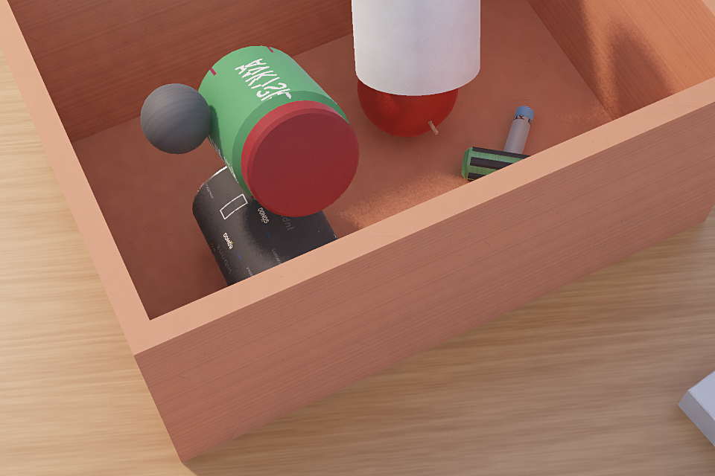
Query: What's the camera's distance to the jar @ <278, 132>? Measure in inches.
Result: 24.2 inches
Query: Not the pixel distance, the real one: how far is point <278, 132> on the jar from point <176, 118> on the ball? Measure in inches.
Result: 2.5 inches
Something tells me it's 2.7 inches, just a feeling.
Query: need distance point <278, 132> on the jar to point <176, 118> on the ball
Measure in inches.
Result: 2.5 inches
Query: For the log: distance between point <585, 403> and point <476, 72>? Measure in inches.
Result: 8.5 inches
